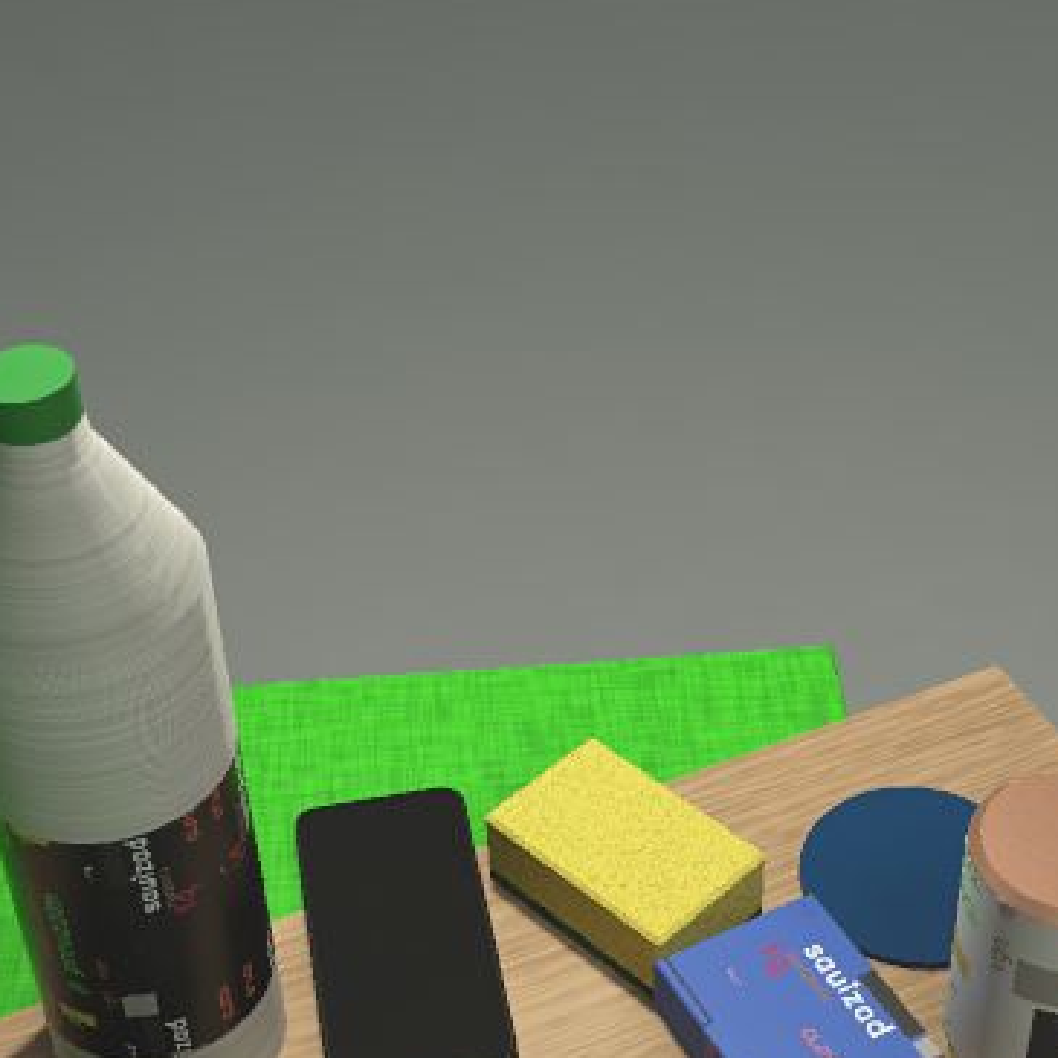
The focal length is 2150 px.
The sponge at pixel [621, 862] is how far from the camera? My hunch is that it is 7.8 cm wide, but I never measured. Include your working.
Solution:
Physical size ≈ 9.9 cm
Endpoints: (525, 790), (716, 932)
Size in the image = √((716 − 525)² + (932 − 790)²) = 238 px
Distance = focal length × physical size / size in the image = 2150 × 9.9 / 238 = 89.4 cm
